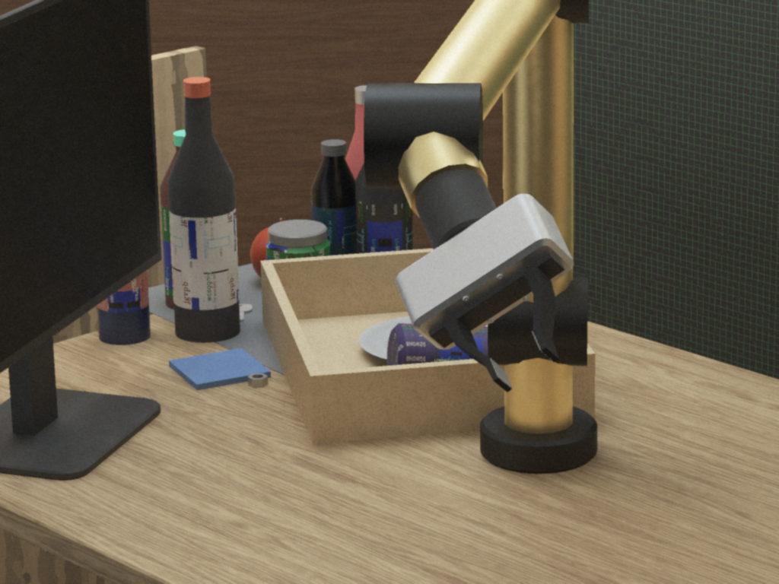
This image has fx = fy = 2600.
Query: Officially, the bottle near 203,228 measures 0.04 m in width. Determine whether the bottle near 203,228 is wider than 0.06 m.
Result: no
